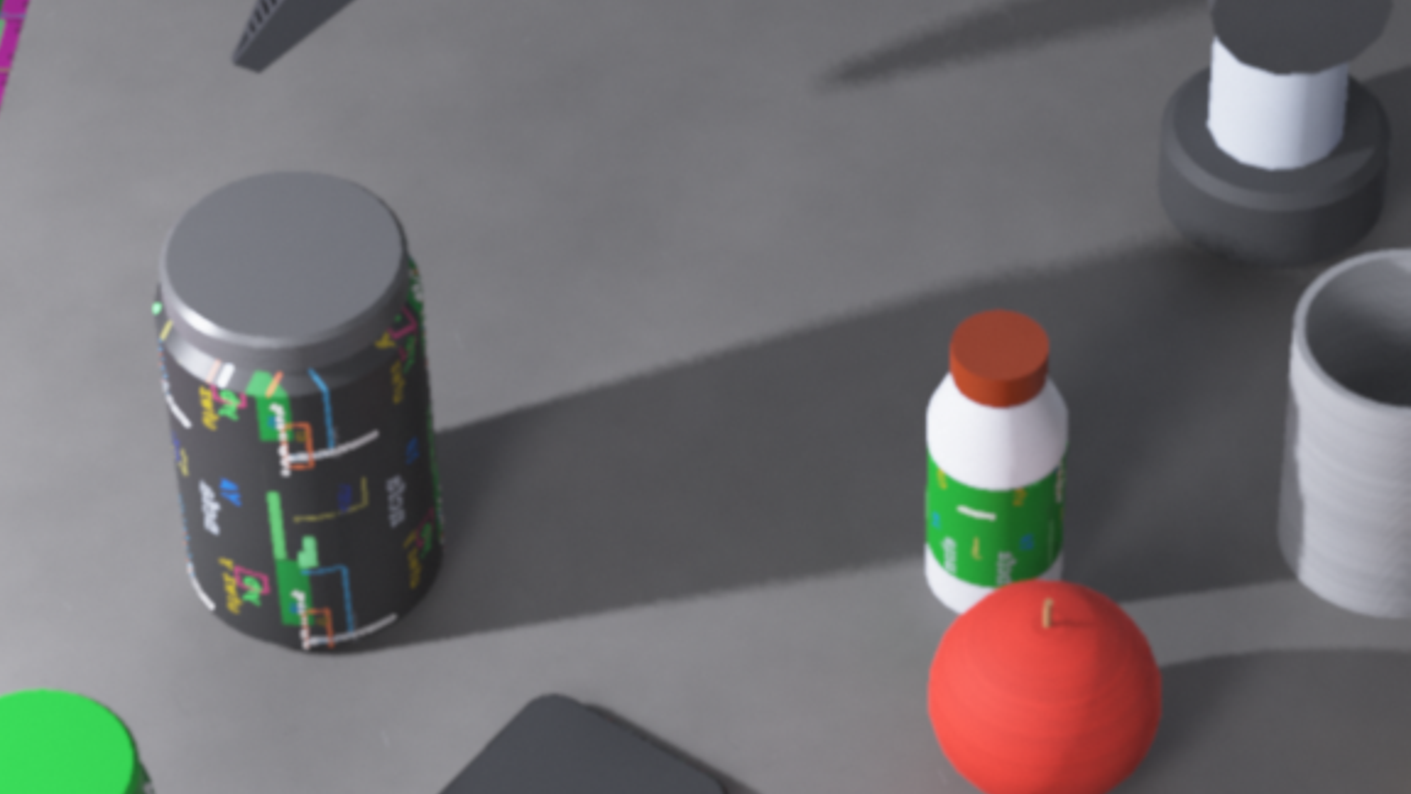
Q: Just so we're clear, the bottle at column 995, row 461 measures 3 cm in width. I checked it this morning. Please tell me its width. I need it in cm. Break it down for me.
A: Real span = 3.0 cm, as given
Answer: 3.0 cm
